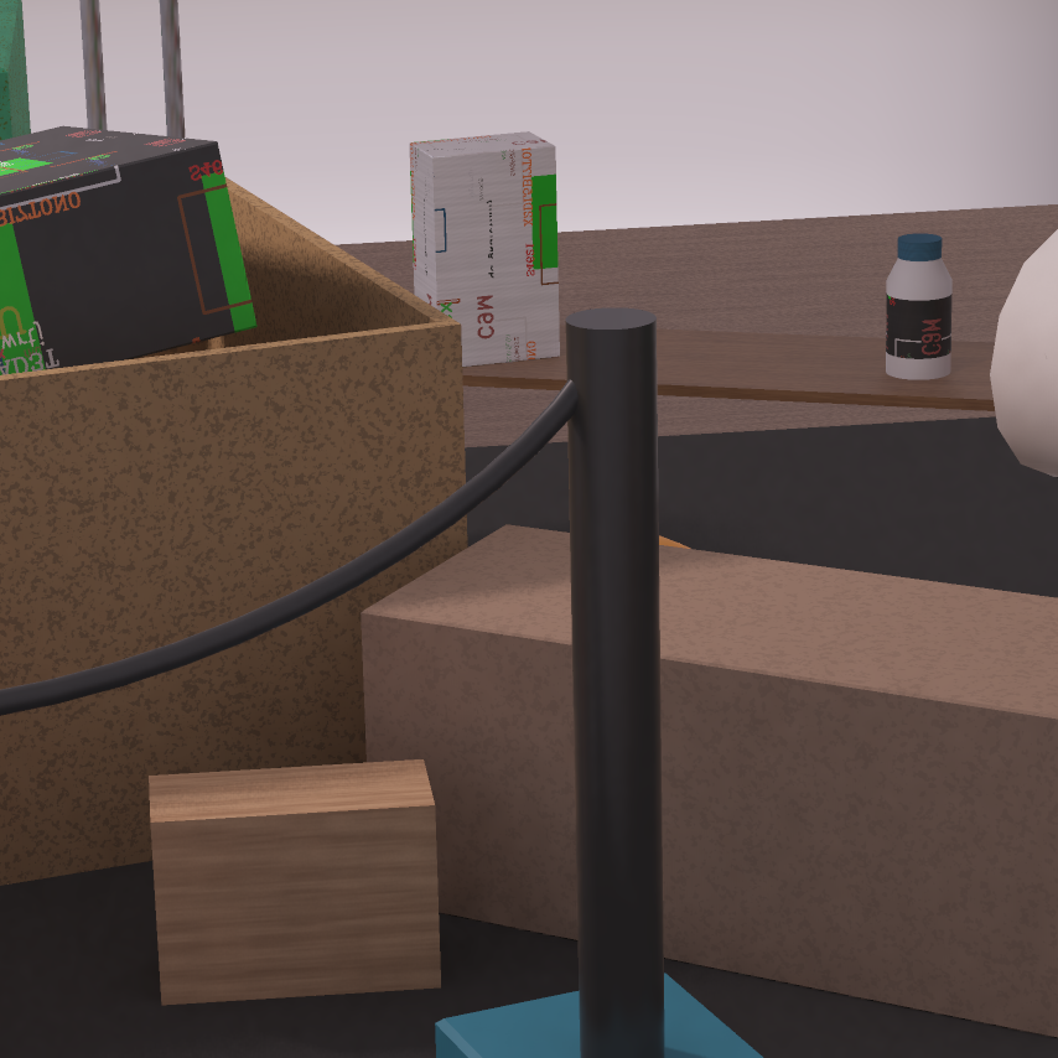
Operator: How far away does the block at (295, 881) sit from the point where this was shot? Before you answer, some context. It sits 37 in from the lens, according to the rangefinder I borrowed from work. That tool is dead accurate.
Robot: 37 in
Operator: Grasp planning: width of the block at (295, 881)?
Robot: 3.1 in
